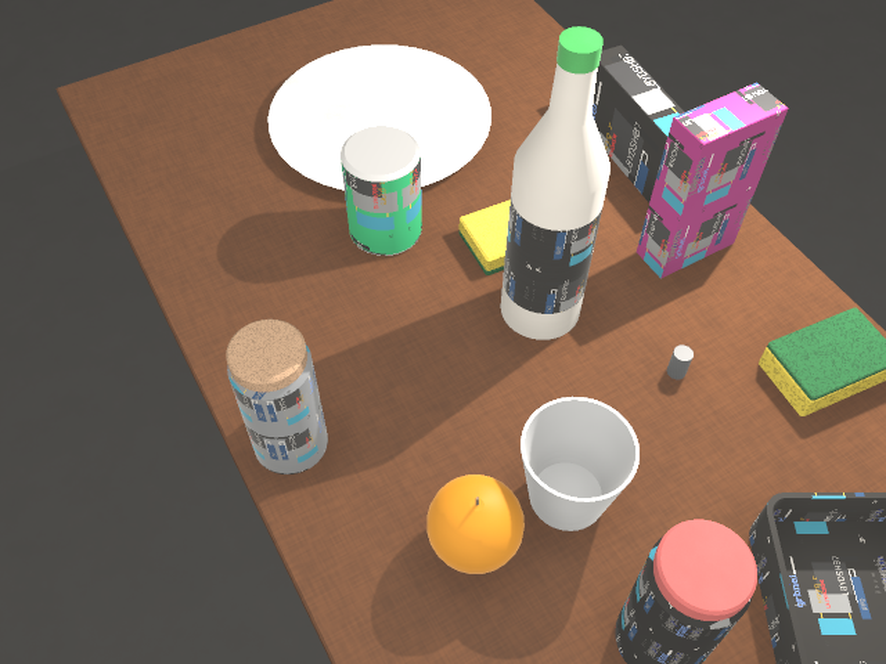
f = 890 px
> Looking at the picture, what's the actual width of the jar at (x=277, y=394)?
5.8 cm.
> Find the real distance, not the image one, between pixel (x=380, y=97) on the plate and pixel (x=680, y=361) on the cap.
47.7 cm.
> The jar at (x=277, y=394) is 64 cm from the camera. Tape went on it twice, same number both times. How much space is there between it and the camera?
64 cm.
